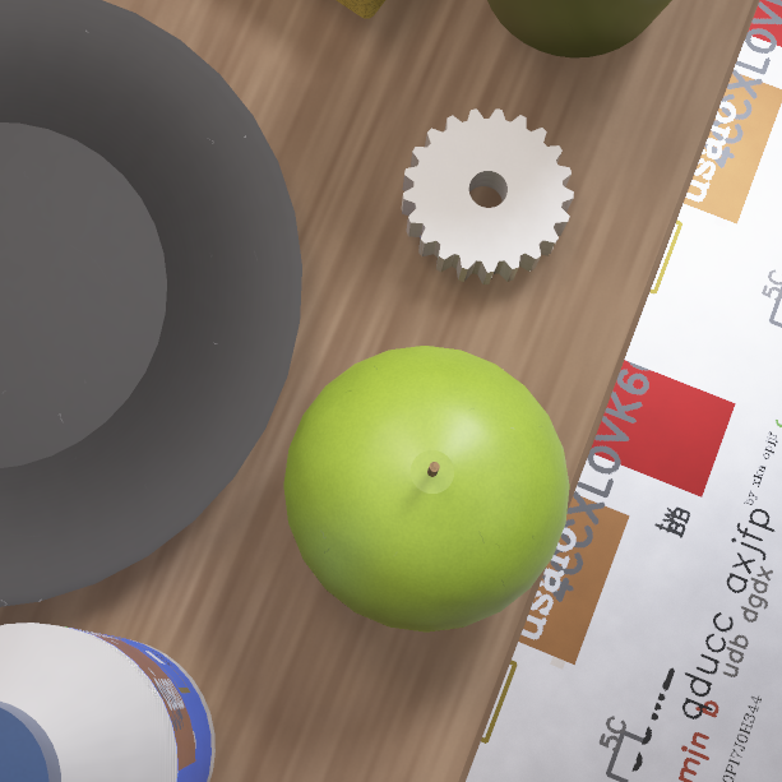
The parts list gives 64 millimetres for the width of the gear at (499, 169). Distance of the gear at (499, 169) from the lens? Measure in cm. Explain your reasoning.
Actual size ≈ 6.4 cm (as stated)
Edge pixels: (412, 159), (560, 233)
Apparent size = √((560 - 412)² + (233 - 159)²) = 165 px
Focal length ≈ 1690 px
Depth = focal length × actual size / apparent size = 1690 × 6.4 / 165 = 65.6 cm
